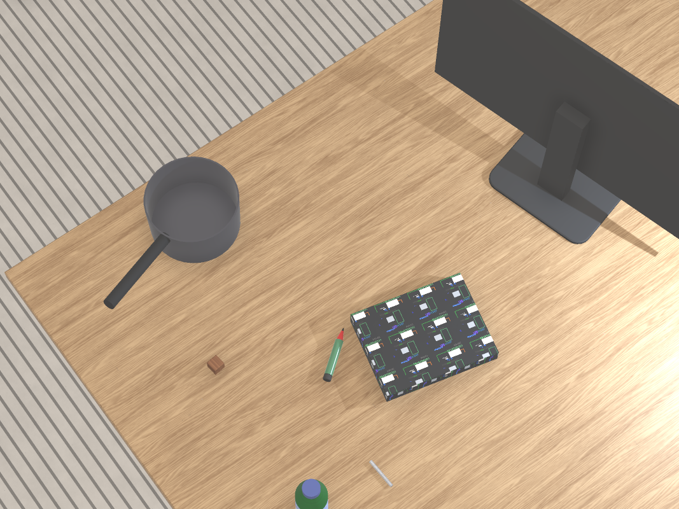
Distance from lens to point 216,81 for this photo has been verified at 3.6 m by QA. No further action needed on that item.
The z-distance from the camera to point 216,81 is 3.6 m.
